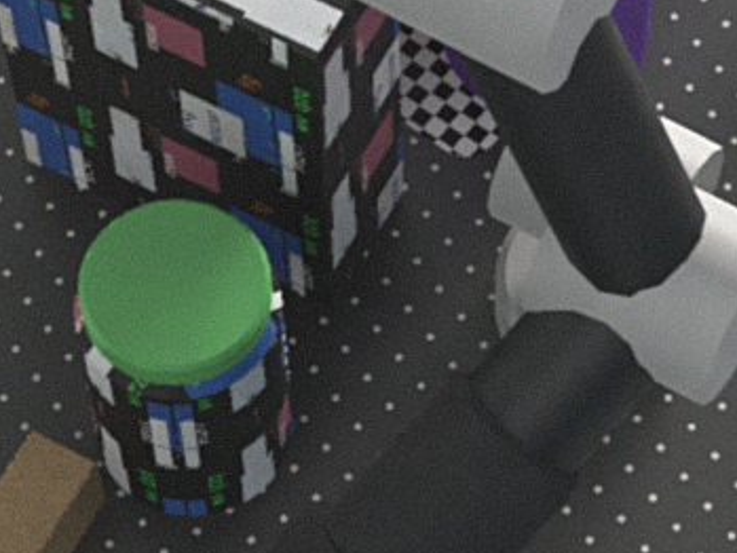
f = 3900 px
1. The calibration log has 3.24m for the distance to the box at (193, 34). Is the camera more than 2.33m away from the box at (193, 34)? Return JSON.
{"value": true}
